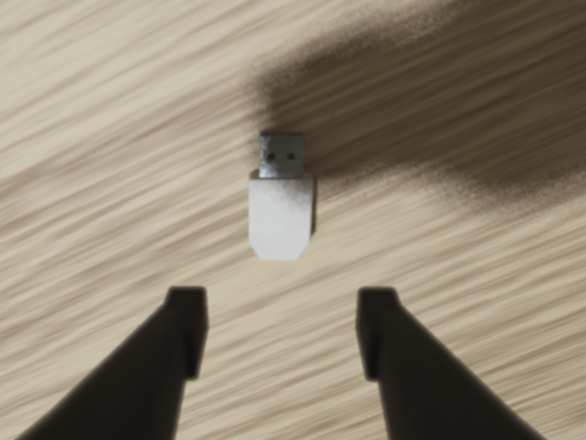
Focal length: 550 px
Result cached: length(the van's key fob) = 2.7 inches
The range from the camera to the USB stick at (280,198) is 6 inches.
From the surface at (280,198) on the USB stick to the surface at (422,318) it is 2.6 inches.
